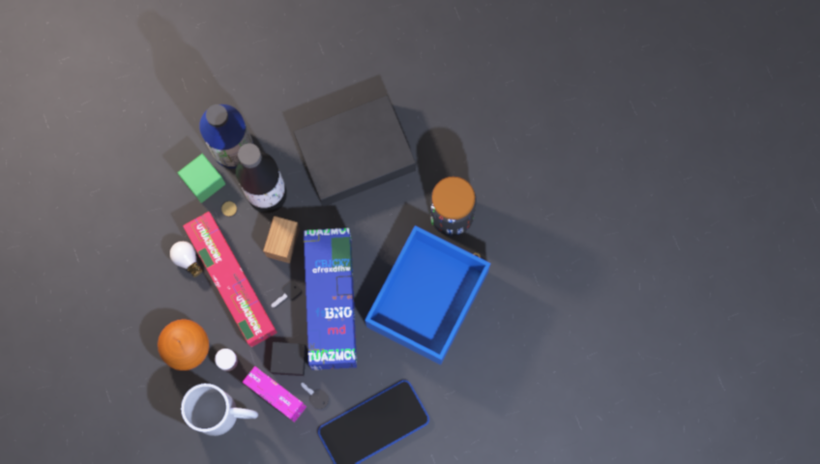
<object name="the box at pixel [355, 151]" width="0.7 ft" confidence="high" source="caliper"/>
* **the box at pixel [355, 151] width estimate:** 0.7 ft.
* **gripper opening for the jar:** 0.3 ft.
